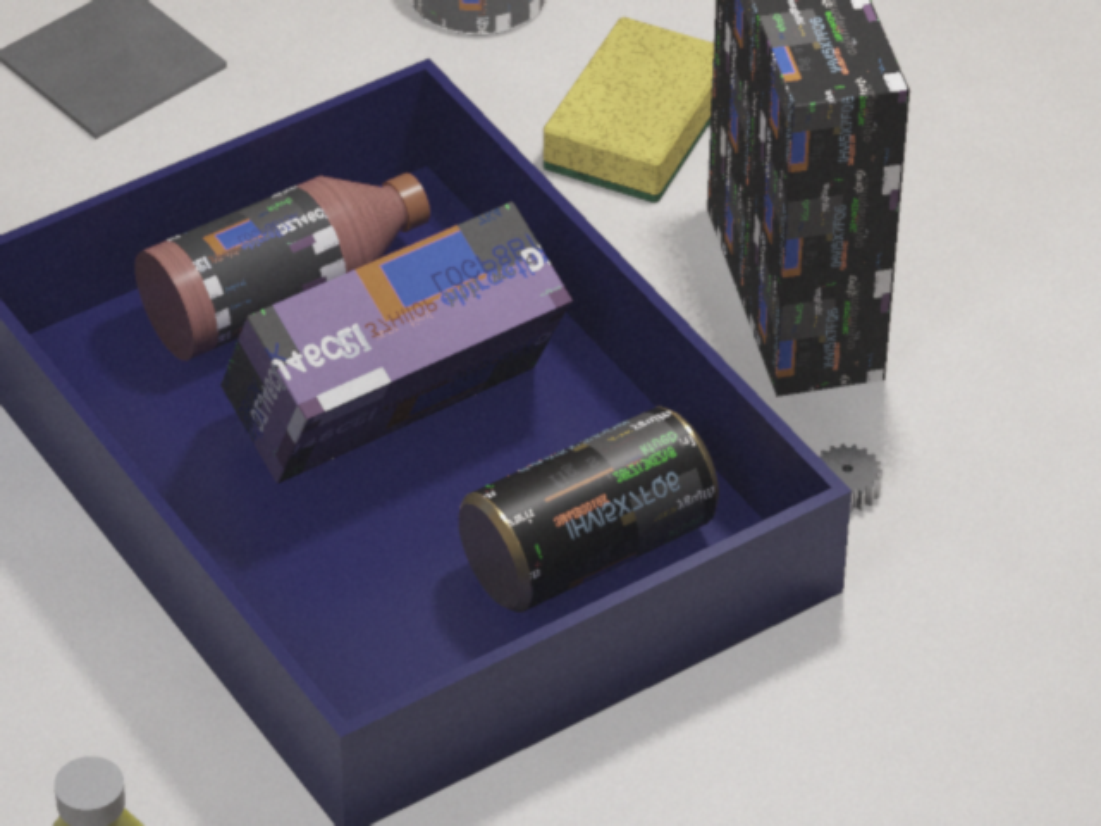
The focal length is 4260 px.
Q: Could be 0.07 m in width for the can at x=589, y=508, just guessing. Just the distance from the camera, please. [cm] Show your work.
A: True size ≈ 6.5 cm
Opposite edges: (561, 451), (616, 566)
Size in the image = √((616 − 561)² + (566 − 451)²) = 127 px
Distance from the camera = focal length × true size / size in the image = 4260 × 6.5 / 127 = 218.0 cm
